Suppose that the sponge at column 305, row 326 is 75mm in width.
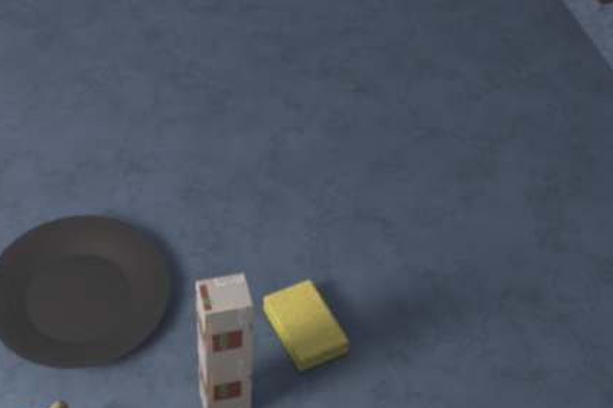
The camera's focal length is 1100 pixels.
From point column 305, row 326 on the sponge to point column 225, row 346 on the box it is 202mm.
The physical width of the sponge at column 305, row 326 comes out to 75mm.
